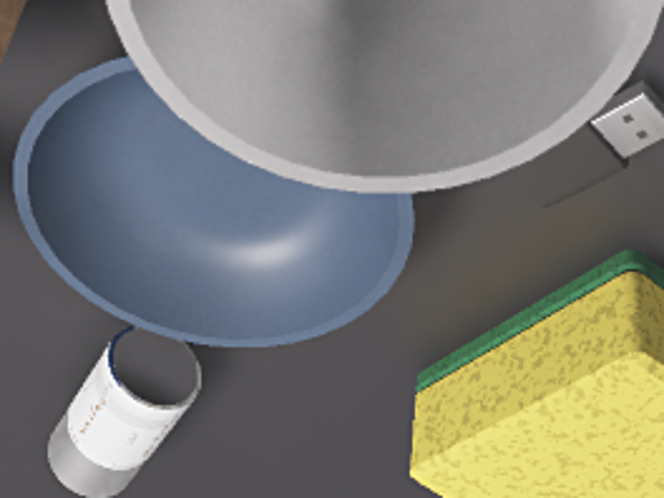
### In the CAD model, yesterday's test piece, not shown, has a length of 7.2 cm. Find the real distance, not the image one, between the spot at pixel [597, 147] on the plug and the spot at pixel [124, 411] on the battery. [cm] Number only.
13.3

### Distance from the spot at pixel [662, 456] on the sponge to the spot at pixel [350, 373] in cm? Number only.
8.4

